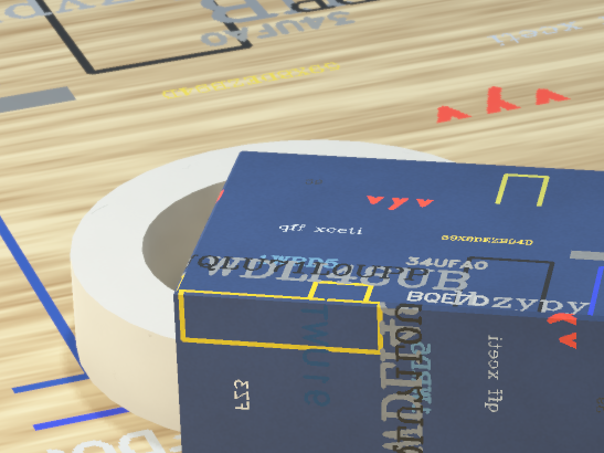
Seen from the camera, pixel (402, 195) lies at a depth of 68.9 cm.
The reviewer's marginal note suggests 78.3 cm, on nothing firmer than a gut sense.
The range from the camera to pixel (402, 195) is 68.9 cm.
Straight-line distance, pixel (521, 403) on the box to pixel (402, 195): 6 cm.
